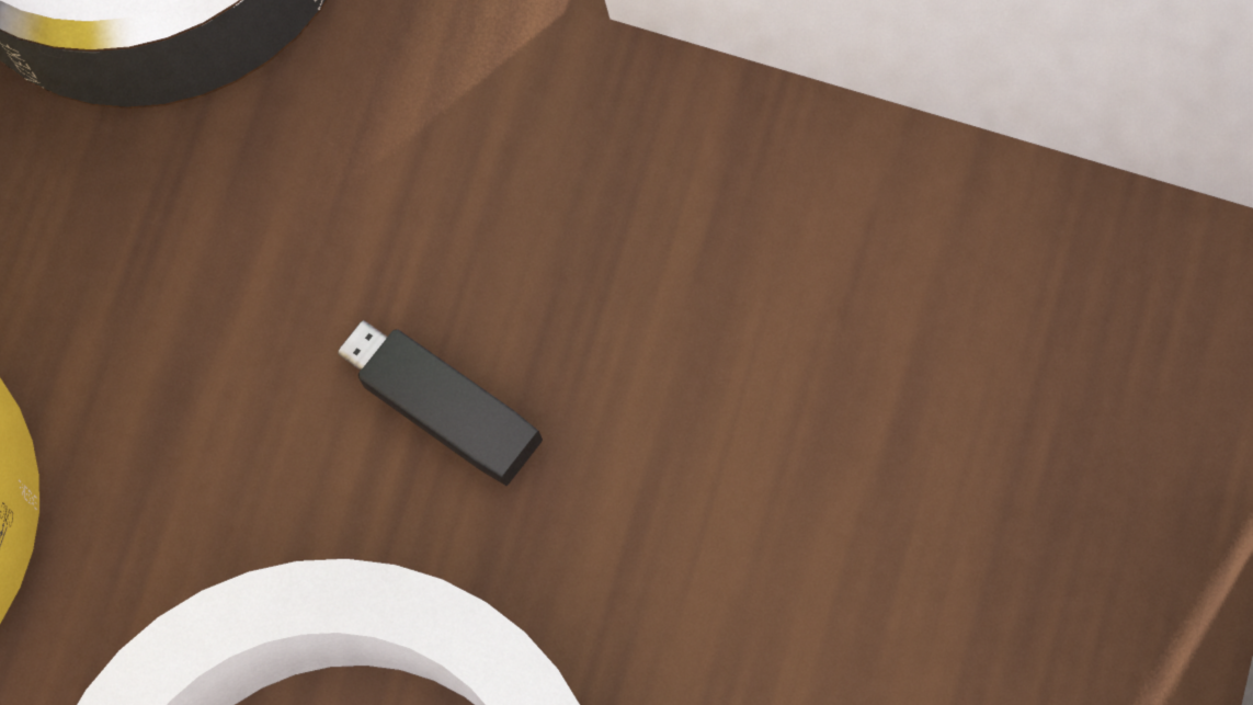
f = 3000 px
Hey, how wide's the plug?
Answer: 1.3 centimeters.
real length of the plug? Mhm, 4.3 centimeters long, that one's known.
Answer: 4.3 centimeters.
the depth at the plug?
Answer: 56.1 centimeters.
